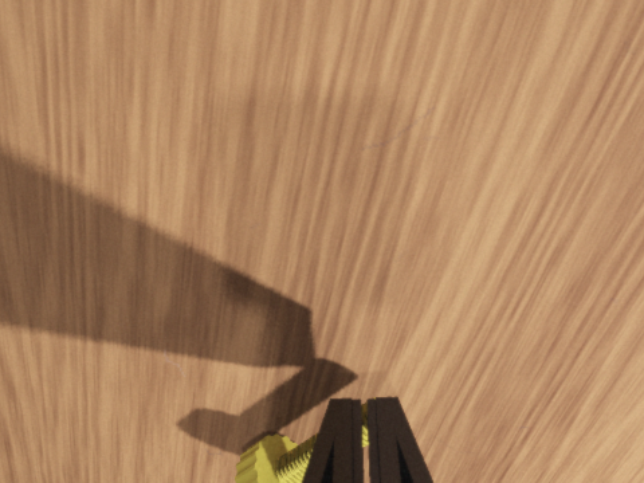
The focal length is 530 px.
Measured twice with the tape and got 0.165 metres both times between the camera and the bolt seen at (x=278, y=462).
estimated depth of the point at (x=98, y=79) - 0.117 metres
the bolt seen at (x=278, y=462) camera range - 0.165 metres
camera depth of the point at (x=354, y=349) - 0.154 metres
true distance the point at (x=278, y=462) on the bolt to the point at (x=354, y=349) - 0.045 metres
